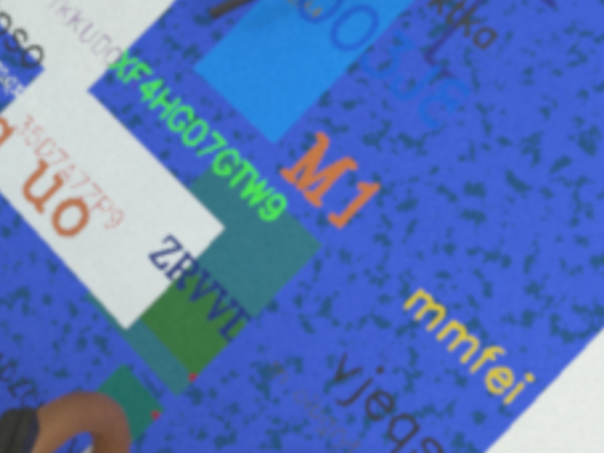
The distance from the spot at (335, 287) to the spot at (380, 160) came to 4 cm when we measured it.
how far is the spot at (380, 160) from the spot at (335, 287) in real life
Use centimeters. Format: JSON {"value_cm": 4}
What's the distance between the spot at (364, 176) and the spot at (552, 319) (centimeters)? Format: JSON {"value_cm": 6.9}
